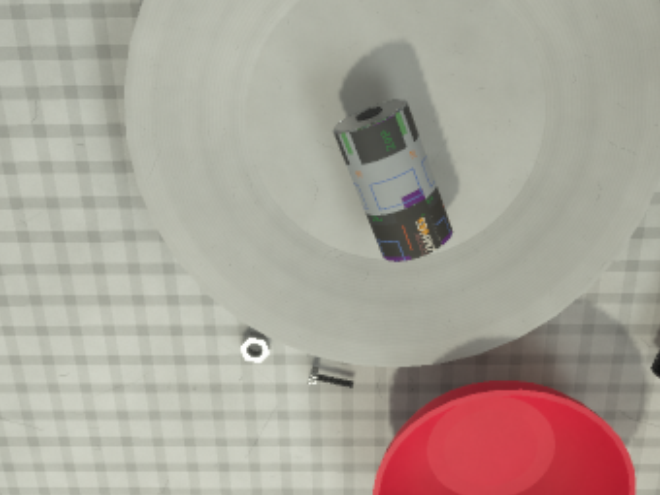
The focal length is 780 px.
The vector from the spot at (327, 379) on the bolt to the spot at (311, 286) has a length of 2 inches.
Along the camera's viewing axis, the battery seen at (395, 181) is 12 inches out.
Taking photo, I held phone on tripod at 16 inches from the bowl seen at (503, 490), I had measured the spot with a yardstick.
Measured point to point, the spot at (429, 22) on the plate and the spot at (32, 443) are 12 inches apart.
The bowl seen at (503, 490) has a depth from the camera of 16 inches.
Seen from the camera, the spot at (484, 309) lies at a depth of 14 inches.
